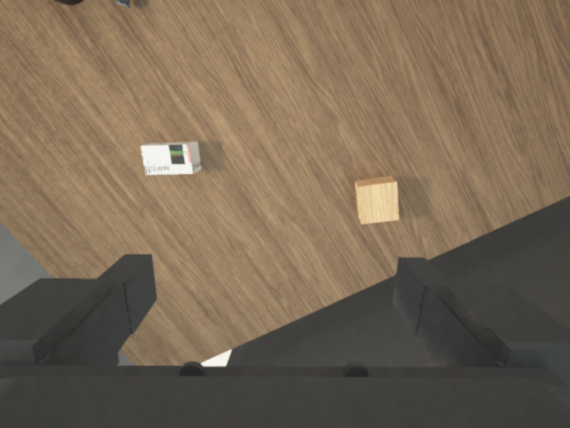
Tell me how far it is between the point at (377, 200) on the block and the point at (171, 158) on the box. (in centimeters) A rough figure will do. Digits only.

29

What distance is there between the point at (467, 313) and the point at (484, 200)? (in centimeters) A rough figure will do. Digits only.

42

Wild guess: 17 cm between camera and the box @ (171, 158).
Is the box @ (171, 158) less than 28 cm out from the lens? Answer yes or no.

No

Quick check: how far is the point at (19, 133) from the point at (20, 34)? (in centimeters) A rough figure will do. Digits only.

14

